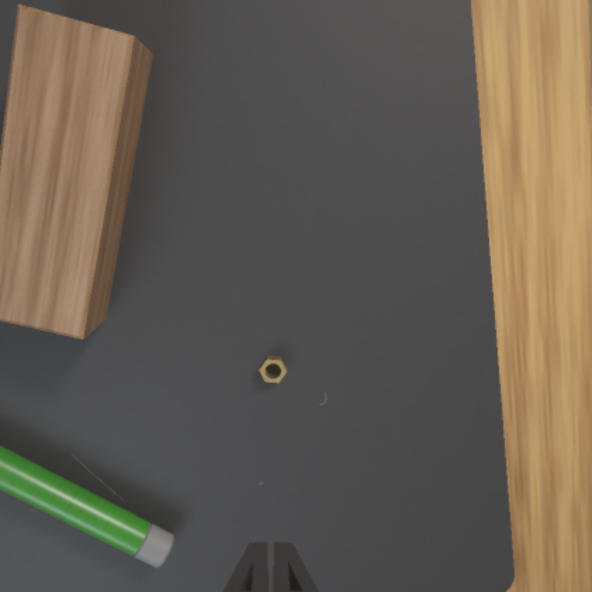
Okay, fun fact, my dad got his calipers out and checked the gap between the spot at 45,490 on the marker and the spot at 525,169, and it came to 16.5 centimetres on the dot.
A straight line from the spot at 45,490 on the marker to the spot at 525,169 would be 16.5 centimetres long.
